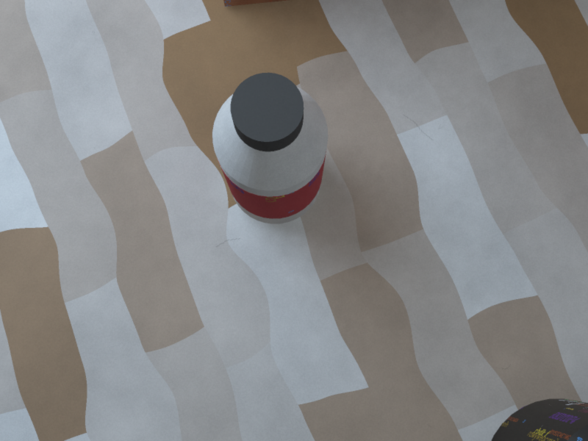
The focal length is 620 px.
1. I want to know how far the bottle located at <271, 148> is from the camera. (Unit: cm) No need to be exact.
~26 cm
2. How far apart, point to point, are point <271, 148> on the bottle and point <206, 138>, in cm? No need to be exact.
~12 cm
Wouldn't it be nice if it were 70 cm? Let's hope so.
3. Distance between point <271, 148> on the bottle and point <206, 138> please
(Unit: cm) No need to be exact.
~12 cm
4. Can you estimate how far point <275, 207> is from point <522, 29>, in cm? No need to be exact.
~20 cm
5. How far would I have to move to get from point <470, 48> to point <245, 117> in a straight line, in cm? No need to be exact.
~19 cm
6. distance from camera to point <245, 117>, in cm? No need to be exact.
~25 cm
